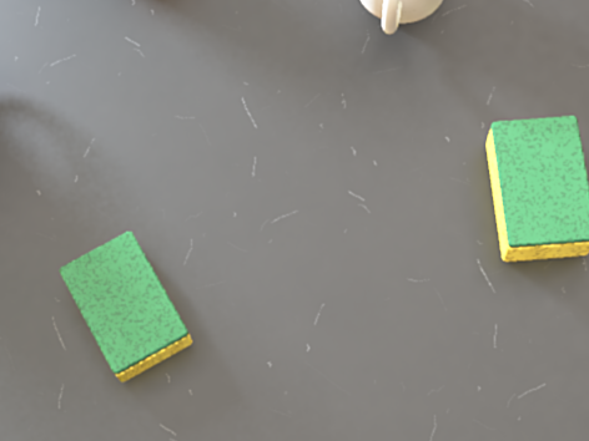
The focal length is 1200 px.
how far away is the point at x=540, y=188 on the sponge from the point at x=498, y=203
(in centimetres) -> They're about 3.3 centimeters apart.
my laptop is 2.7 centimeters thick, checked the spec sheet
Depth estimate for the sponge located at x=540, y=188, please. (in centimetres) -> The sponge located at x=540, y=188 sits about 82.7 centimeters away.
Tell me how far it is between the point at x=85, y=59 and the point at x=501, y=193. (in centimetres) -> Around 33.1 centimeters.
